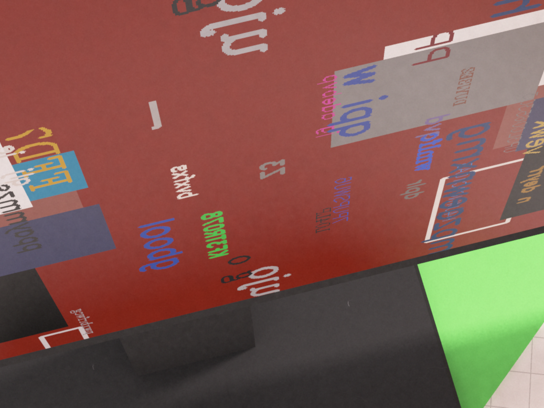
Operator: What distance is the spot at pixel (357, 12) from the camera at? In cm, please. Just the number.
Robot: 32.5
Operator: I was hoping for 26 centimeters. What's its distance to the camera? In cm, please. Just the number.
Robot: 32.5
